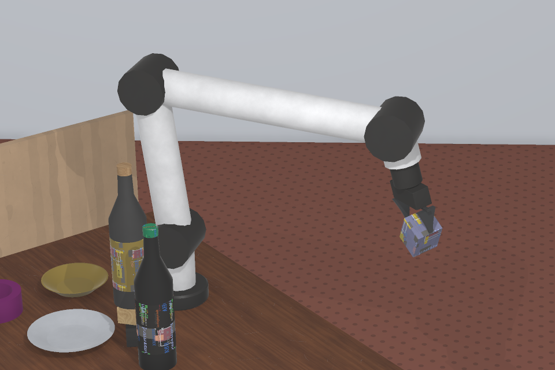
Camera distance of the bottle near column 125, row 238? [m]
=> Approximately 3.03 m
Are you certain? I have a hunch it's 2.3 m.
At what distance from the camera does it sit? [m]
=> Approximately 3.03 m
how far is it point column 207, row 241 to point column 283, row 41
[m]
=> Approximately 0.96 m
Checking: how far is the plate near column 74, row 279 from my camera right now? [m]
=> Approximately 3.38 m
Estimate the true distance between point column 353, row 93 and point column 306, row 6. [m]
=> Approximately 0.38 m
